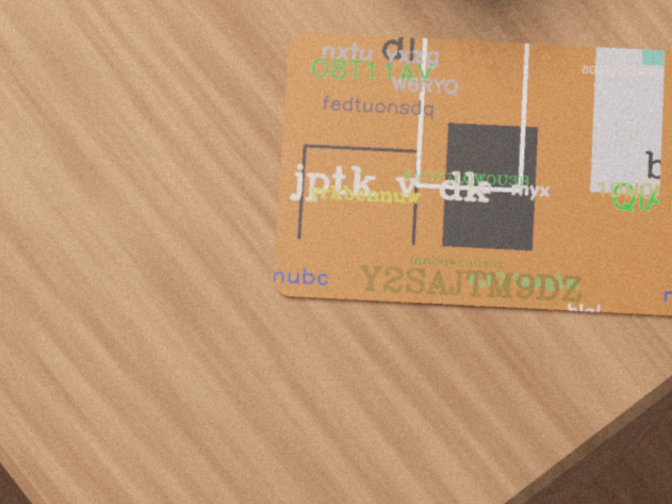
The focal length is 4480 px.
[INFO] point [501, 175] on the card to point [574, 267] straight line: 24 millimeters
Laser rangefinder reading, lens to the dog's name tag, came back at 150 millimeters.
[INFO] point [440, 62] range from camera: 879 millimeters
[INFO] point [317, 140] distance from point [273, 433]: 59 millimeters
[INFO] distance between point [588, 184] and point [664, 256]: 21 millimeters
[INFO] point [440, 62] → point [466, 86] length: 7 millimeters
